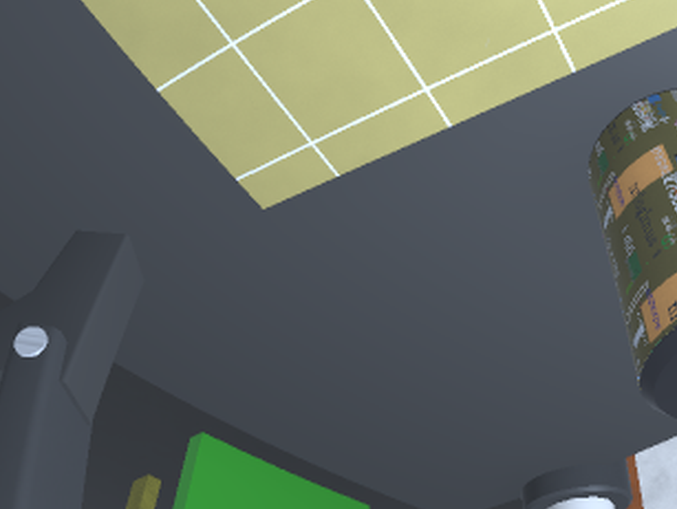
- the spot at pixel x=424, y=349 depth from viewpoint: 36.3 cm
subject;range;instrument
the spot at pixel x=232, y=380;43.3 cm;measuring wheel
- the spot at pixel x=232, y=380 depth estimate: 43.3 cm
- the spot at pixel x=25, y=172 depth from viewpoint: 31.7 cm
